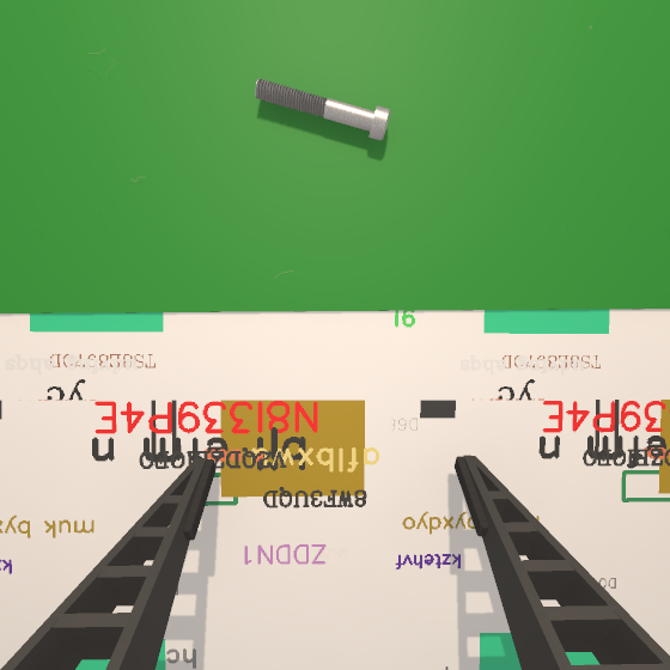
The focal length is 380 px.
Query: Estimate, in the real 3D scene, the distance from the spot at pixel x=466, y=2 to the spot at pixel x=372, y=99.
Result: 0.045 m
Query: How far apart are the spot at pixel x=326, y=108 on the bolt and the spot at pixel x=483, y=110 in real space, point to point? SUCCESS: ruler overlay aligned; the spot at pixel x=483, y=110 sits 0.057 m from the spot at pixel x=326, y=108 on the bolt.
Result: 0.057 m
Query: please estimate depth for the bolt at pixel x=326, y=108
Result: 0.126 m
